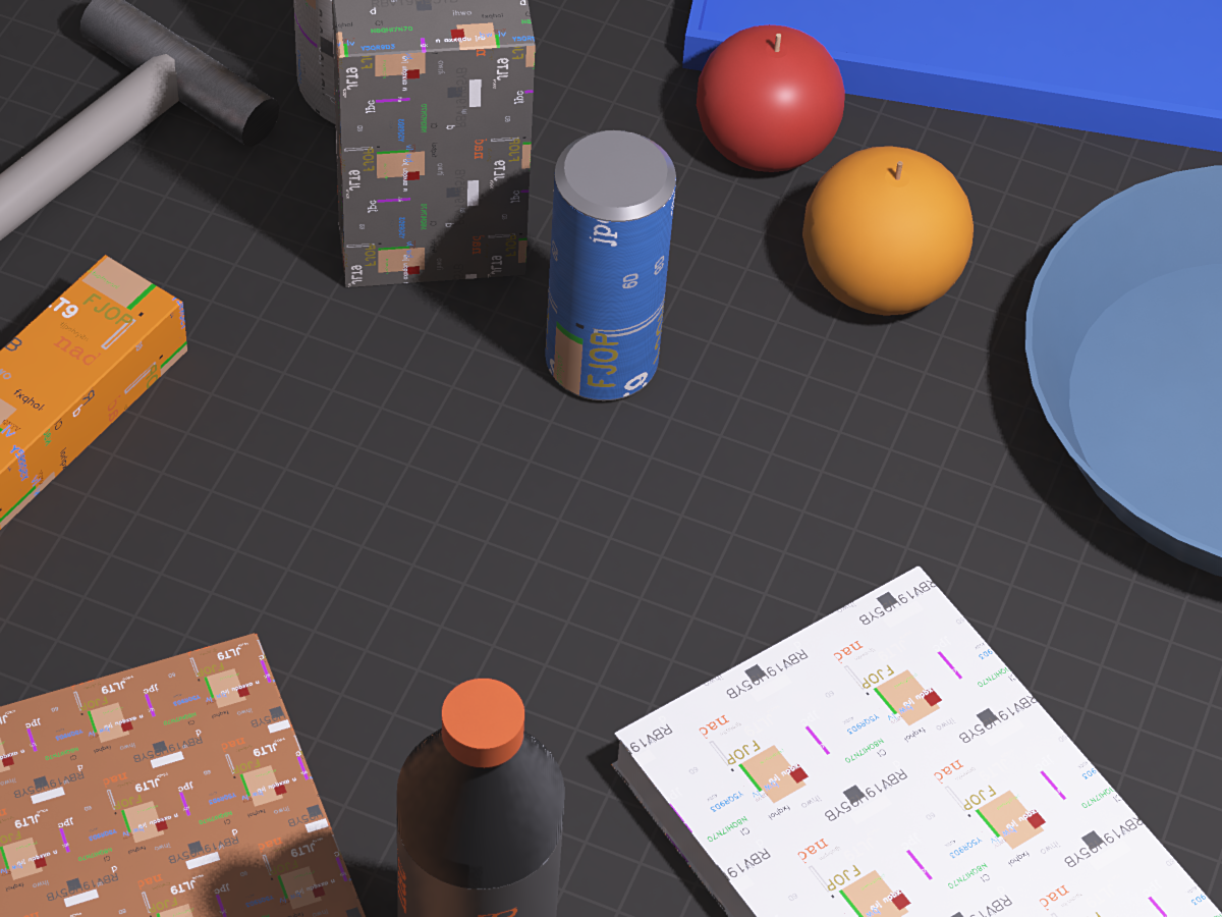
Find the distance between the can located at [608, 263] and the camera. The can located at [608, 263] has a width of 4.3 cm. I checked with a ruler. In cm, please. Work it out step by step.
Real size: about 4.3 cm (given)
Edges: (549, 262), (667, 268)
Size in pixels = sqrt((667 - 549)^2 + (268 - 262)^2) = 118 px
Focal length: about 3130 px
Depth = focal length * real size / size in pixels = 3130 * 4.3 / 118 = 114.1 cm
